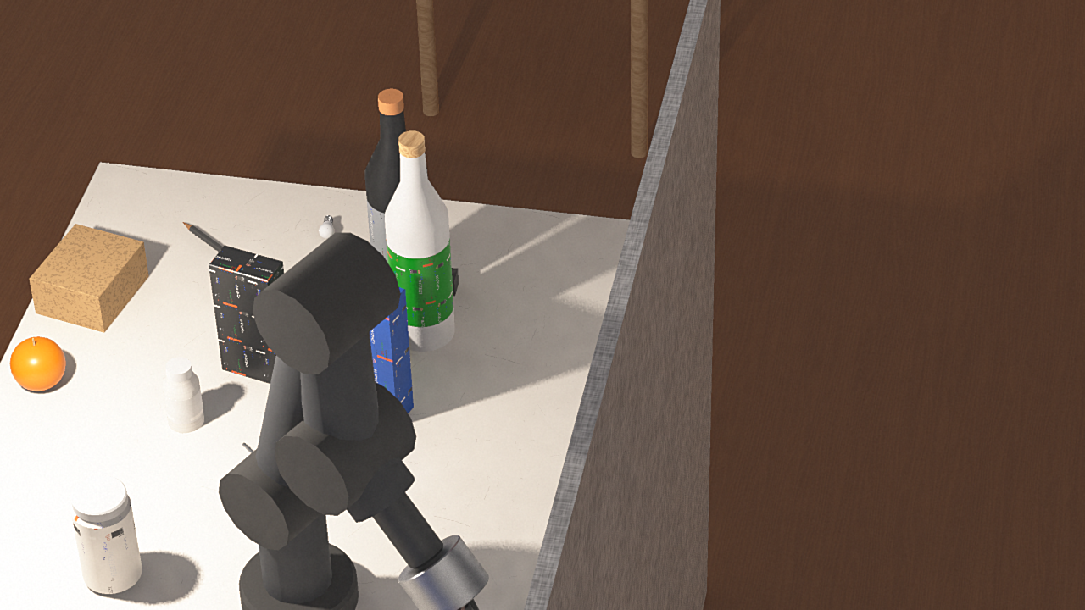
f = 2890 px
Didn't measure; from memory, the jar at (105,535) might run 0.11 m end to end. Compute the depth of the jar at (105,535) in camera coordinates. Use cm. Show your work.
Physical size ≈ 13.7 cm
Opposite edges: (95, 476), (115, 592)
Size in the image = √((115 - 95)² + (592 - 476)²) = 118 px
Depth = focal length × physical size / size in the image = 2890 × 13.7 / 118 = 335.5 cm
